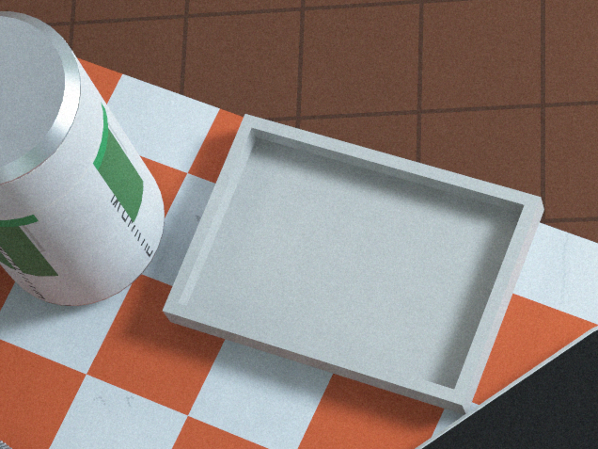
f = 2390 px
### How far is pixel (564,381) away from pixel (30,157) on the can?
approx. 8.1in

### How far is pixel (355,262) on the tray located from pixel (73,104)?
approx. 5.5in

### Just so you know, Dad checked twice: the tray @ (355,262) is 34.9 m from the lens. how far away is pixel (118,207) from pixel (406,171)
approx. 4.3in

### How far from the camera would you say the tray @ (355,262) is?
That 34.9 m doesn't fit this picture. I'd estimate 34.9in.

